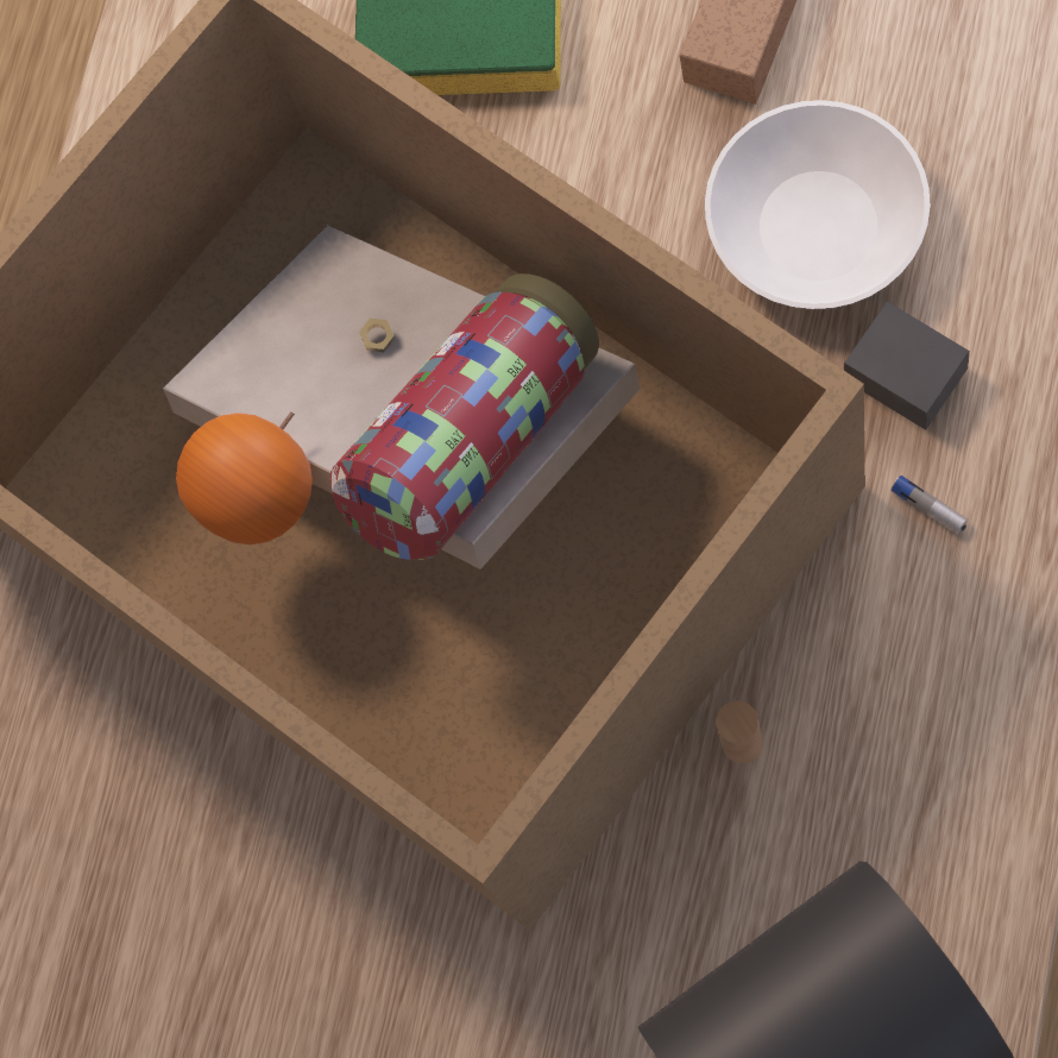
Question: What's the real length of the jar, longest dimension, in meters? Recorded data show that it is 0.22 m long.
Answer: 0.22 m

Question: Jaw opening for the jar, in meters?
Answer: roughly 0.09 m

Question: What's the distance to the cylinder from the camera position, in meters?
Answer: roughly 1.79 m

